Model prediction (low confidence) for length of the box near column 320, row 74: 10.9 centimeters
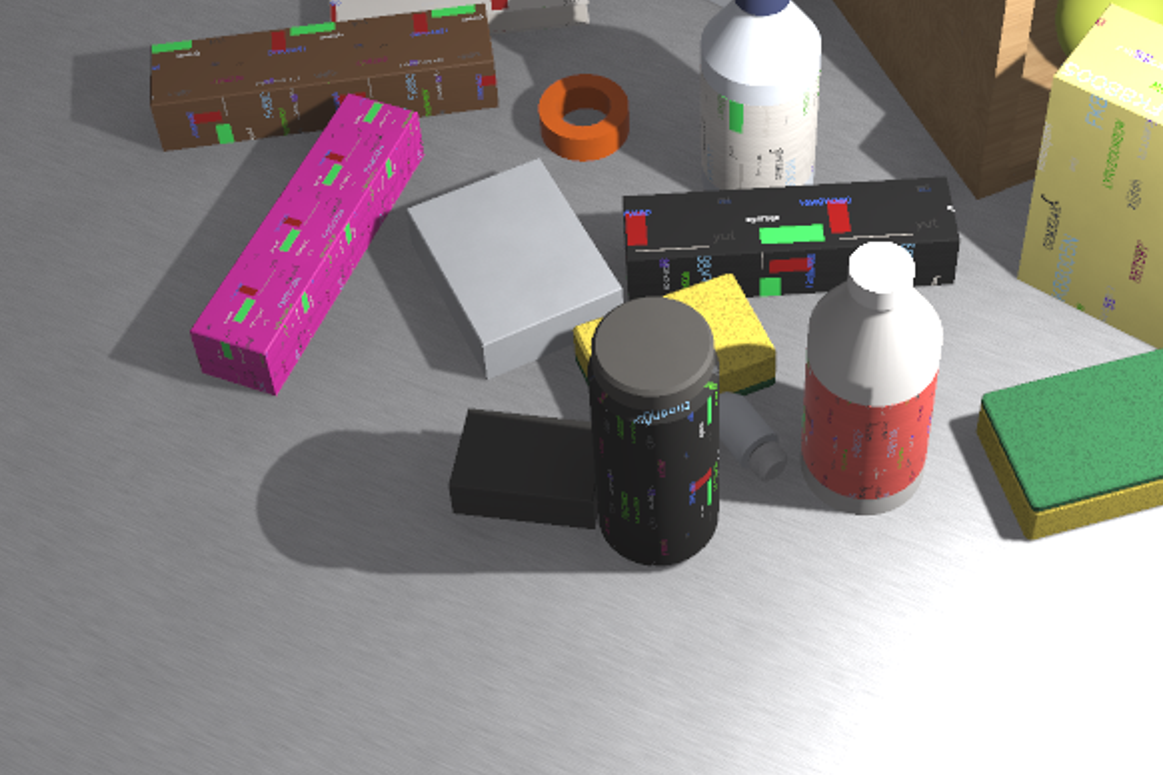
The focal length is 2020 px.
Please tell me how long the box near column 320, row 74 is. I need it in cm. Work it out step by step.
Depth ≈ 117.3 cm
Edges: (151, 99), (492, 55)
Size in the image = √((492 − 151)² + (99 − 55)²) = 344 px
Real size = depth × size in the image / focal length = 117.3 × 344 / 2020 = 20.0 cm
